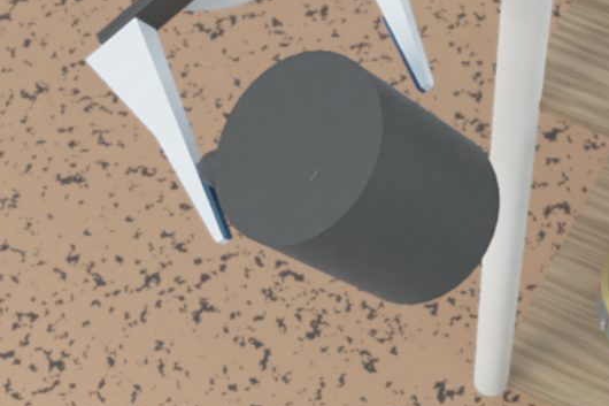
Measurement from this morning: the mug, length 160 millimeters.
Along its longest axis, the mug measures 160 millimeters.
